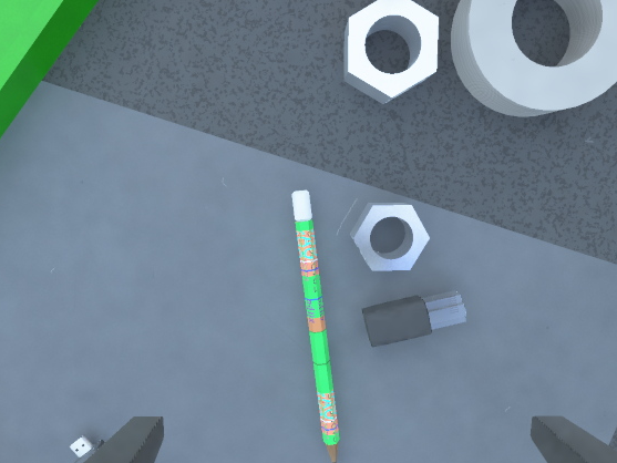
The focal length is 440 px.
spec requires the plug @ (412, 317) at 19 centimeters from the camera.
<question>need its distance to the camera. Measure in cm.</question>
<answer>approximately 17.7 centimeters</answer>
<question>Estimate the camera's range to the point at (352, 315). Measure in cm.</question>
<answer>approximately 19 centimeters</answer>
